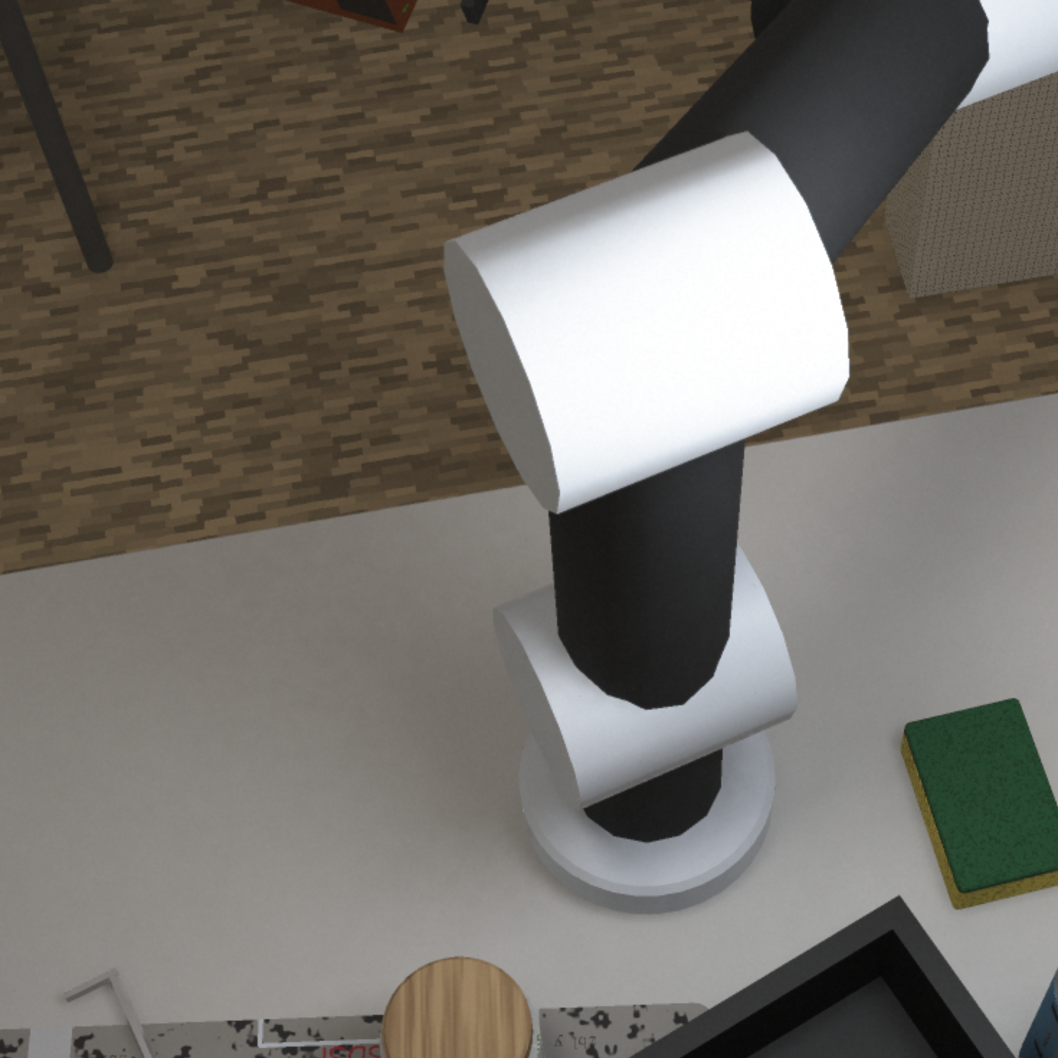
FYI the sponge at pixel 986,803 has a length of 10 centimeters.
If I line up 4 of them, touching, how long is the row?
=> 40 centimeters
